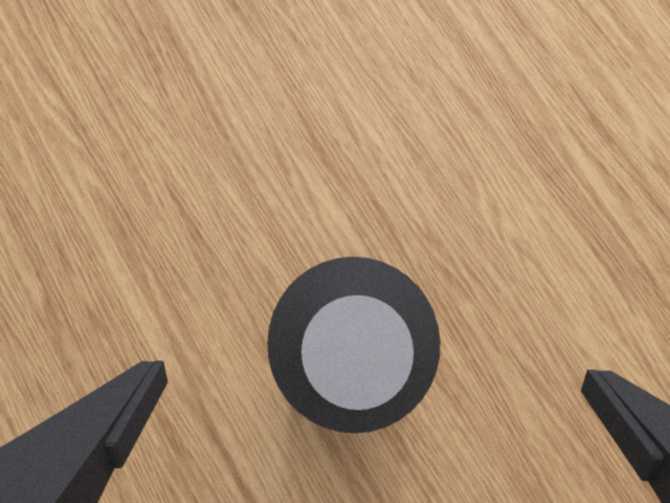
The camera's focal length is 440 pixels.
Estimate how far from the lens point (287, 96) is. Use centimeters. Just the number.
27.6
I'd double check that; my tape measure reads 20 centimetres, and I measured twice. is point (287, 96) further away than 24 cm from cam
No.
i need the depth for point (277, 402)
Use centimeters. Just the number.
18.1
